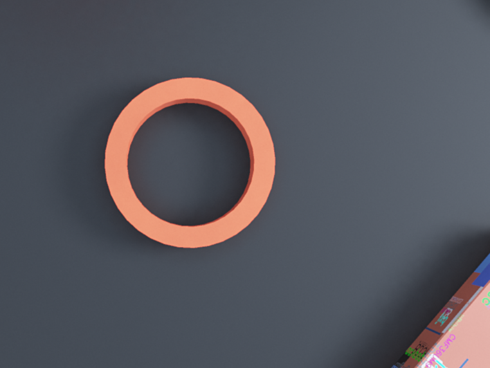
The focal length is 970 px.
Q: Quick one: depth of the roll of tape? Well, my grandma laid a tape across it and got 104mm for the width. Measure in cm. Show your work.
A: Real size = 10.4 cm (from the question)
Endpoints: (106, 158), (274, 166)
Size in pixels = √((274 - 106)² + (166 - 158)²) = 168 px
Depth = focal length · real size / size in pixels = 970 · 10.4 / 168 = 60.0 cm
